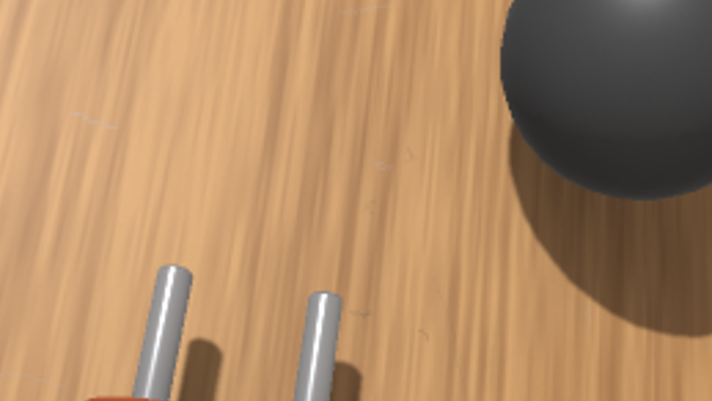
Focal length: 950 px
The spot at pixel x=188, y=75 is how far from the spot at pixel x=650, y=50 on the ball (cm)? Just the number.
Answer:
7
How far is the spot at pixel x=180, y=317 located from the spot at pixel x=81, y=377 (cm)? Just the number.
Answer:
2
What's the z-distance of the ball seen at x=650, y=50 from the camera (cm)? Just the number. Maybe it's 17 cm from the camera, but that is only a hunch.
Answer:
11
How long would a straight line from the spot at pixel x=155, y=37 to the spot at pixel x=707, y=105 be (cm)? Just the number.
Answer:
8
